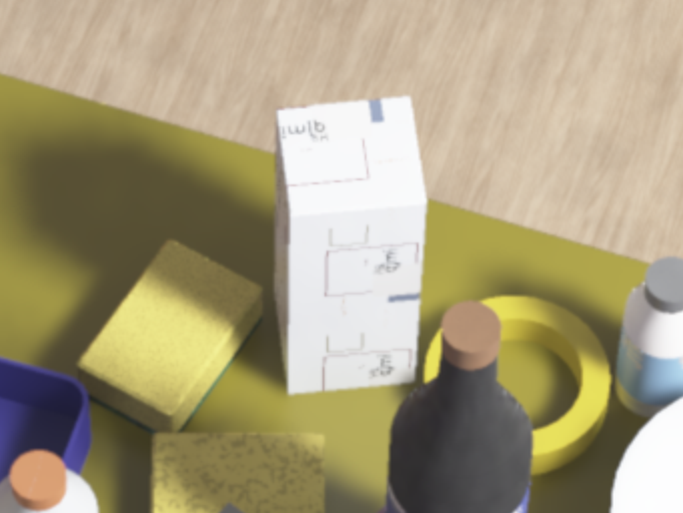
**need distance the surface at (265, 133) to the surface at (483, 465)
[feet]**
Approx. 5ft.

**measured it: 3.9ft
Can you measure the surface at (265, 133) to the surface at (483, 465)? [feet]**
3.9ft.

